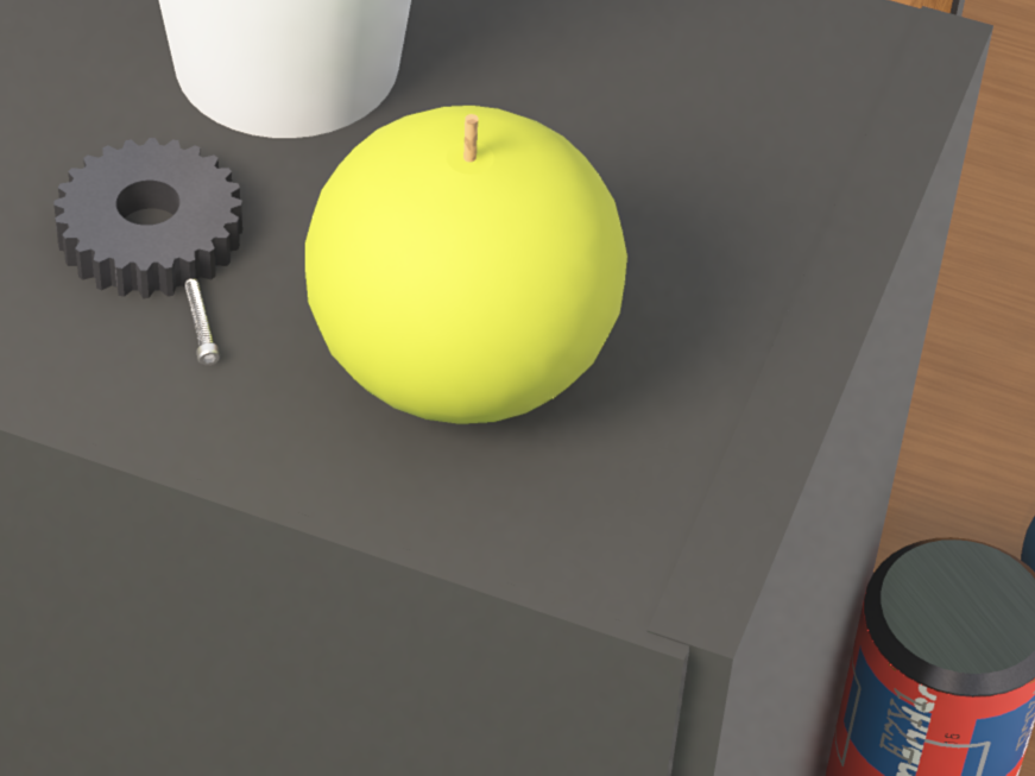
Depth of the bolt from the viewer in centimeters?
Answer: Seen from the camera, the bolt lies at a depth of 58 cm.
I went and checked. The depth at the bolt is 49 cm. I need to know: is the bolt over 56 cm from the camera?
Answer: no
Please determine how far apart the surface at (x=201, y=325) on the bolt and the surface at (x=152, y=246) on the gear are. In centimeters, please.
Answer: Taking depth into account, the surface at (x=201, y=325) on the bolt and the surface at (x=152, y=246) on the gear are 2 cm apart.
